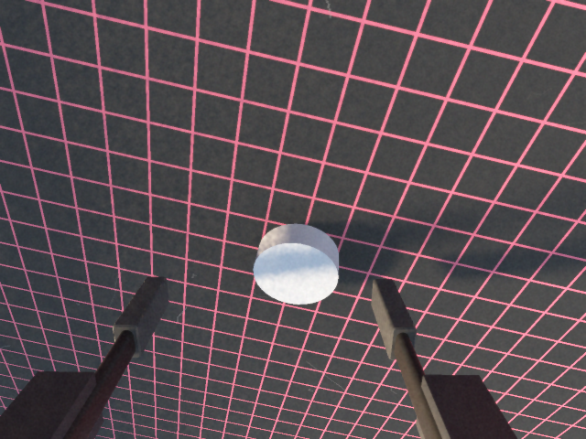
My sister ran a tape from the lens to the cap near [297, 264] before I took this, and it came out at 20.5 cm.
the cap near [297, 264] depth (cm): 20.5
